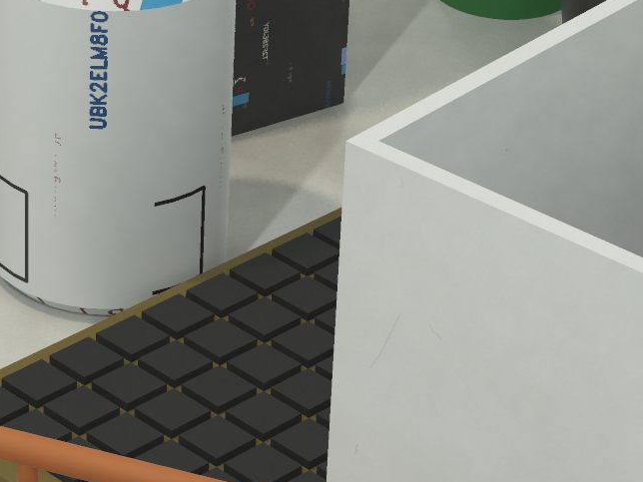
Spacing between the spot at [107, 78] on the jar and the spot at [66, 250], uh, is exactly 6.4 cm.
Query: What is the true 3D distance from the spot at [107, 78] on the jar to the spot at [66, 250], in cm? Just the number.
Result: 6.4
